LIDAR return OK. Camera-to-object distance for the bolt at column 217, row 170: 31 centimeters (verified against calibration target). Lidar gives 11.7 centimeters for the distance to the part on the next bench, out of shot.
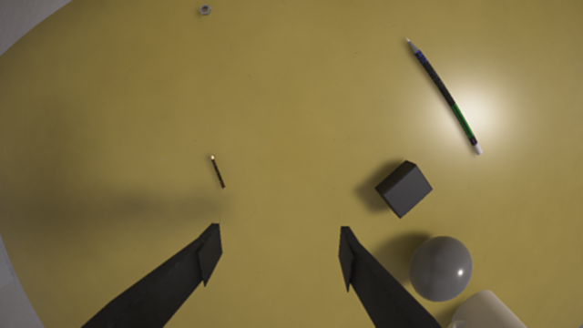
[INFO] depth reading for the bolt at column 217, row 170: 31 centimeters
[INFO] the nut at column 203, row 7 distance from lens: 27.6 centimeters
